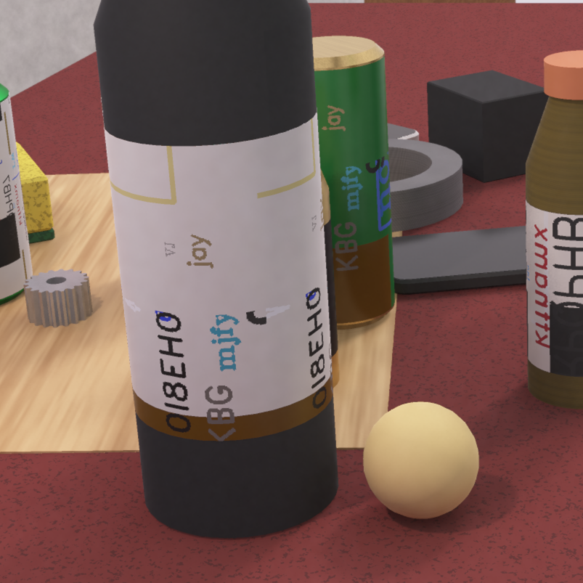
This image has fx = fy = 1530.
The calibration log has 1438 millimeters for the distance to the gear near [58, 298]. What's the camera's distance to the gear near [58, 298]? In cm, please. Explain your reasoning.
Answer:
Depth = 143.8 cm (from the question)
There's nothing to calculate: the depth is 143.8 cm.
